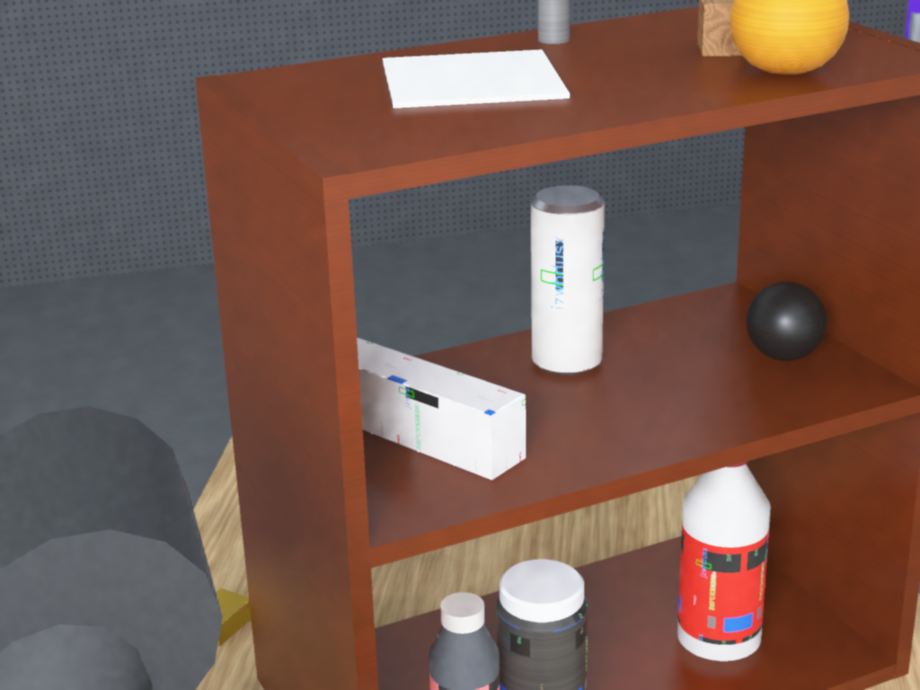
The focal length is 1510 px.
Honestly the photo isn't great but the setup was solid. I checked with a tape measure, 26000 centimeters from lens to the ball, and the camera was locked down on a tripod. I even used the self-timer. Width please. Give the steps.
26000 centimeters can't be right, so I'll go by the picture.
Distance from the camera ≈ 111.9 cm
Endpoints: (746, 321), (827, 321)
Size in pixels = 827 - 746 = 81 px
Real size = distance from the camera × size in pixels / focal length = 111.9 × 81 / 1510 = 6.0 cm
